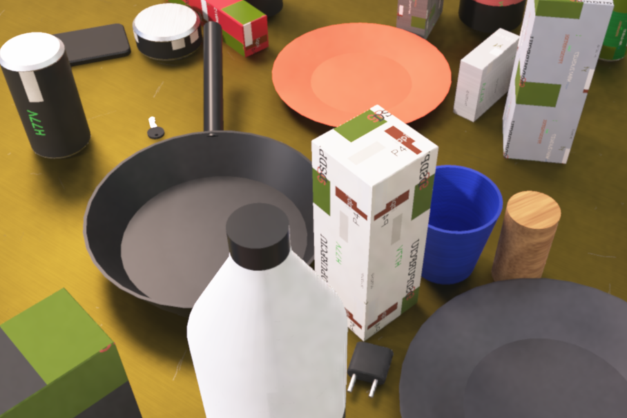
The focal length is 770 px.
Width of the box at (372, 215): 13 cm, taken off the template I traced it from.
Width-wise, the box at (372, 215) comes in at 13 cm.
